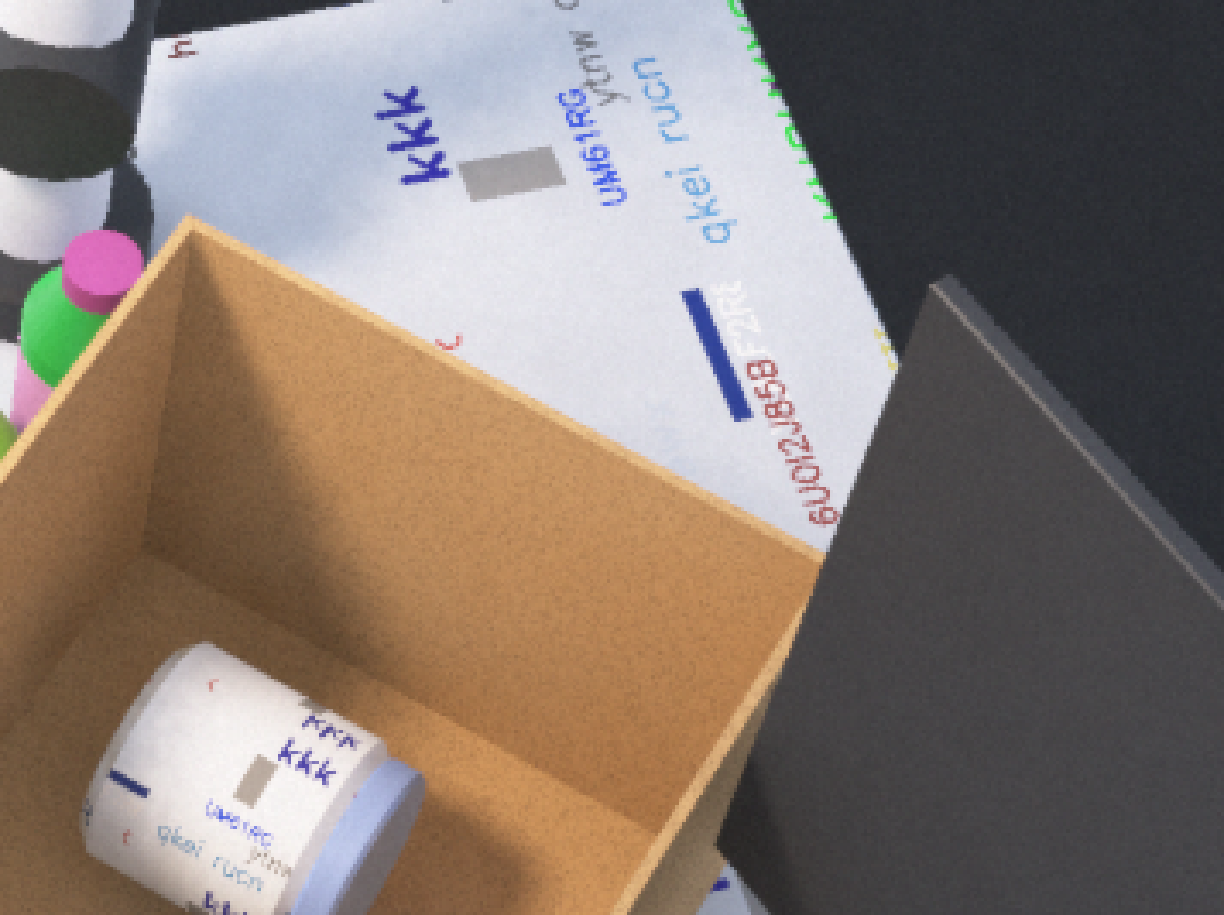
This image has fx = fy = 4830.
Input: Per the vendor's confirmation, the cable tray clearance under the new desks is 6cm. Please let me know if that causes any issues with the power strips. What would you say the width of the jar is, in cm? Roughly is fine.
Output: 11
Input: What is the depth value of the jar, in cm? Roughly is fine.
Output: 173
